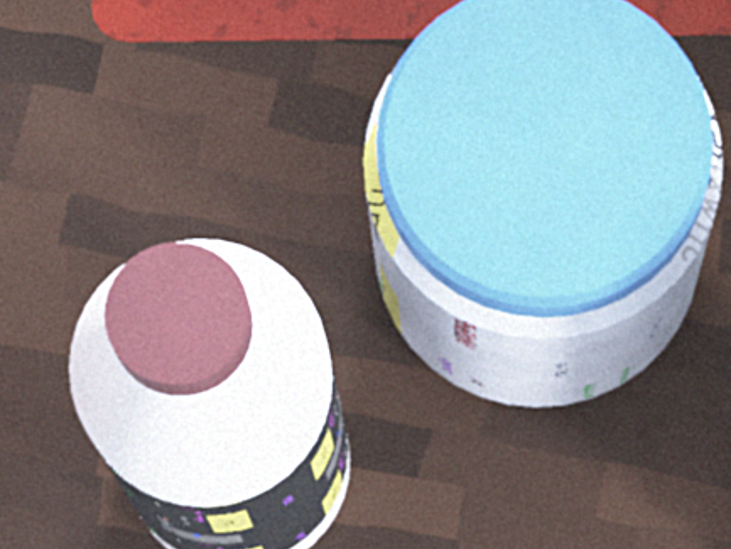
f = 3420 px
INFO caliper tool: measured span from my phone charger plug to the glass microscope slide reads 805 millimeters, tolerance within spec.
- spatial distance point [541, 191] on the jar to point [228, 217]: 138 millimeters.
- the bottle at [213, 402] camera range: 725 millimeters.
